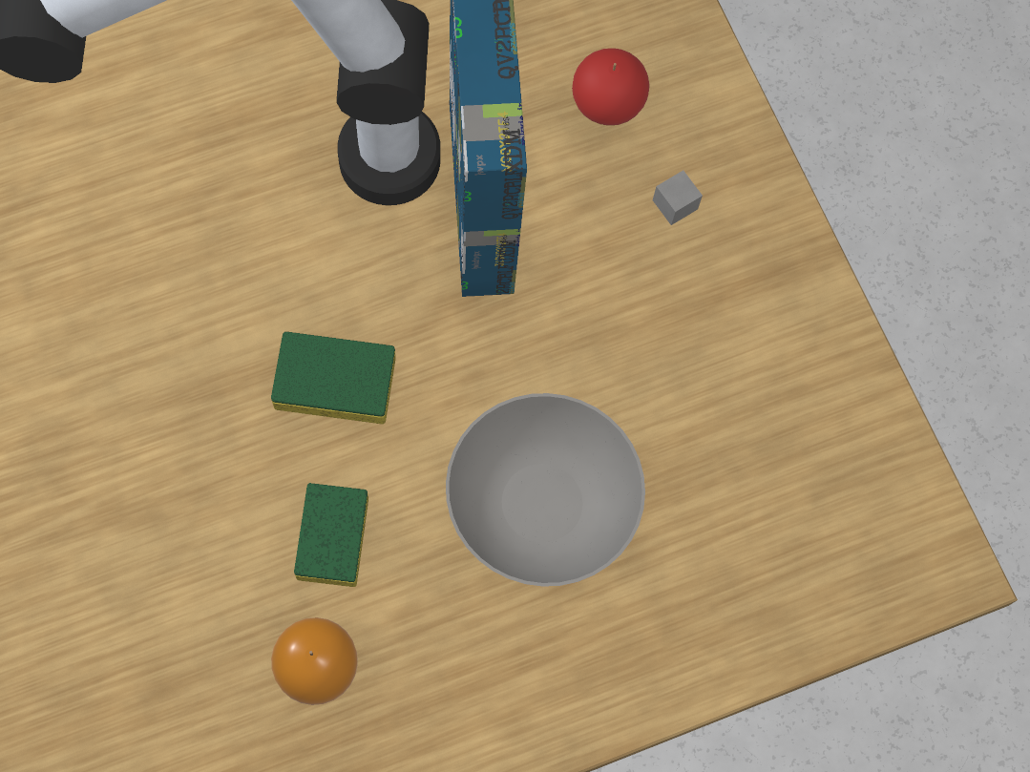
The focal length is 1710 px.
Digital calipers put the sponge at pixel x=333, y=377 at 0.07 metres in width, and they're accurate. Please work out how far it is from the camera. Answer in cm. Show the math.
Actual size ≈ 7.0 cm, as given
Endpoints: (328, 417), (338, 339)
Size in pixels = √((338 - 328)² + (417 - 339)²) = 79 px
Distance from the camera = focal length × actual size / size in pixels = 1710 × 7.0 / 79 = 151.5 cm
